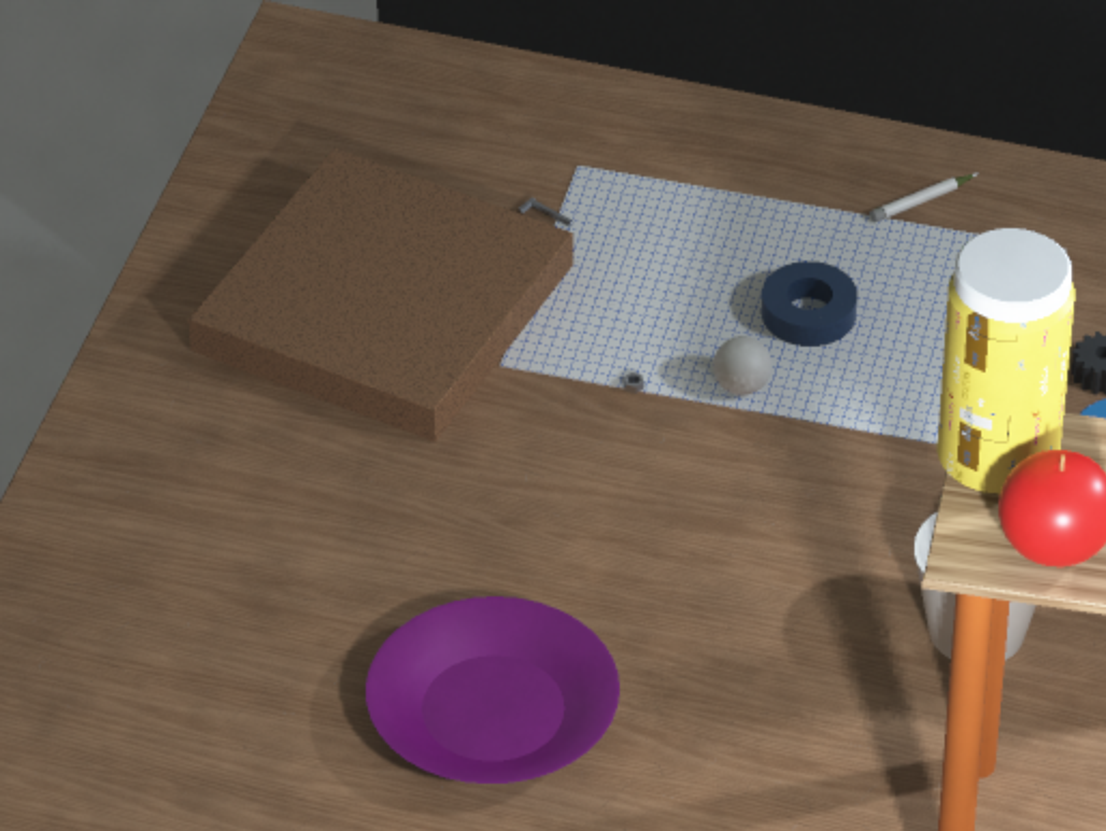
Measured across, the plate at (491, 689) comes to 0.16 meters.
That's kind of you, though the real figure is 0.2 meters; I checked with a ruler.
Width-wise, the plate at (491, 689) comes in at 0.2 meters.
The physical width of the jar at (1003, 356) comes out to 0.09 meters.
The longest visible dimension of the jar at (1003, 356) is 0.2 meters.
